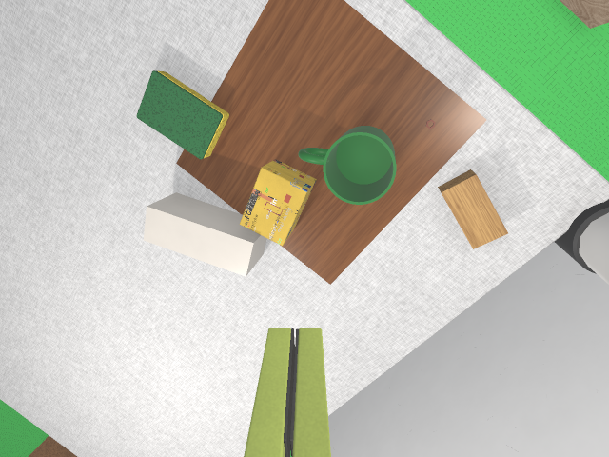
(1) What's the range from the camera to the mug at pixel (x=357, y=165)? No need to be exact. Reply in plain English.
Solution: It's roughly 18 in from the lens.
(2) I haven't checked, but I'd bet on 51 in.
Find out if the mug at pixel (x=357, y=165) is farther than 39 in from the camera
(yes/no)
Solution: no
